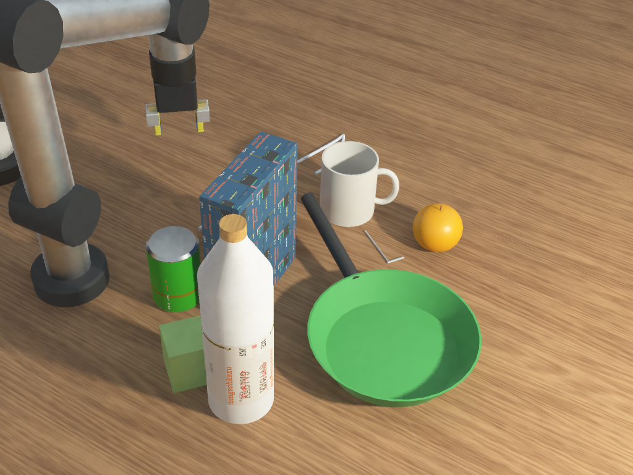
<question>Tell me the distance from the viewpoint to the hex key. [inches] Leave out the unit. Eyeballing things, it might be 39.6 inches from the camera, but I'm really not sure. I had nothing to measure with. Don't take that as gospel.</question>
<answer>54.2</answer>
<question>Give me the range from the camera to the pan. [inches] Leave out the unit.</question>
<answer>49.5</answer>
